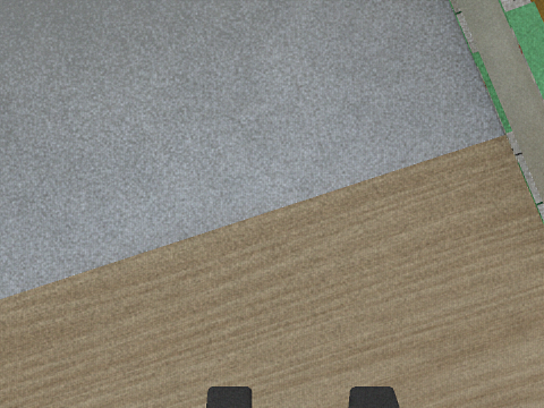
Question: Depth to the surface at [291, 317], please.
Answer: 17.9 cm.

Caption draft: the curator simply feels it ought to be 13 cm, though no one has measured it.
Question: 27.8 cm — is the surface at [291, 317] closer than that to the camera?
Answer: Yes.

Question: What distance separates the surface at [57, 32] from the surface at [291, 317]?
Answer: 12.7 cm.

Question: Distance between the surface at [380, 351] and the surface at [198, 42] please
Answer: 11.8 cm.

